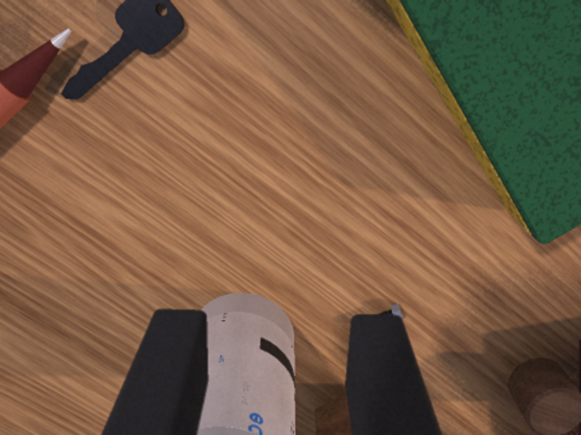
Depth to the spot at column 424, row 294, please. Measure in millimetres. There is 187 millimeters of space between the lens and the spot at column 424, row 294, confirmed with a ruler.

187 millimeters

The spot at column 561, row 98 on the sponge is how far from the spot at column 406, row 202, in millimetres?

~56 millimeters

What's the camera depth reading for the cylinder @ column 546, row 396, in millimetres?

~181 millimeters

